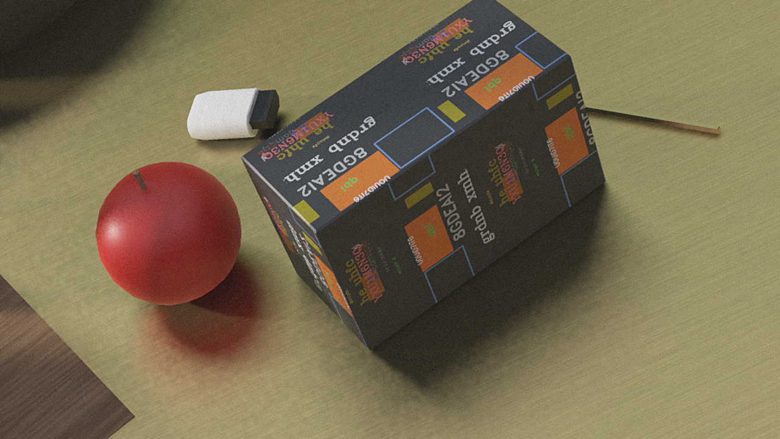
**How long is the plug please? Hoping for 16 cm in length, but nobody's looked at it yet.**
Roughly 4.3 cm at its longest.

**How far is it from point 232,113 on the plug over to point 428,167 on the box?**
Roughly 16.9 cm in a straight line.

